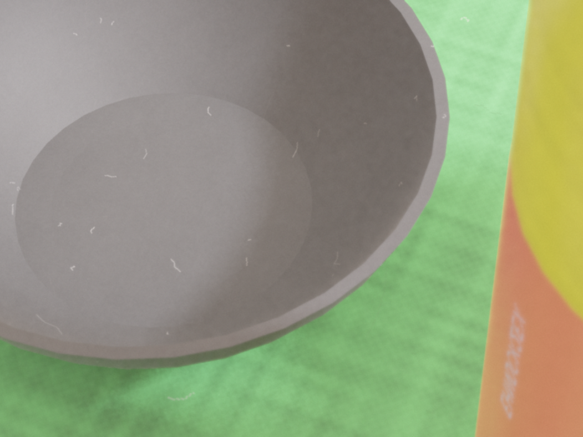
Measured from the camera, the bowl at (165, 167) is 42 cm away.
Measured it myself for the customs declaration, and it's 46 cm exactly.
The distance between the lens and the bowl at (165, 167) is 46 cm.
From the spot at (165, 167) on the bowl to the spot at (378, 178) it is 6 cm.
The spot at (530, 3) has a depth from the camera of 23 cm.
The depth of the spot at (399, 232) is 40 cm.
